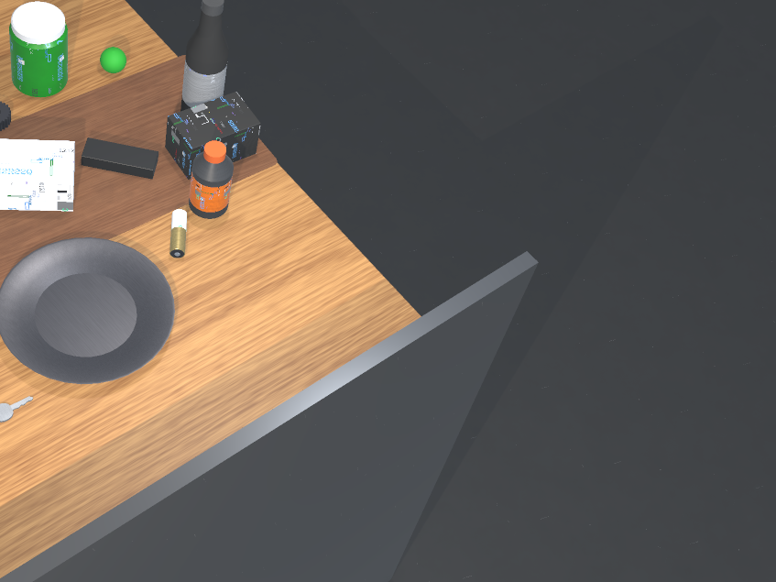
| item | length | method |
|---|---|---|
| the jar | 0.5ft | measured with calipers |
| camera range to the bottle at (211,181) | 6.5ft |
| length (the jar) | 0.5ft |
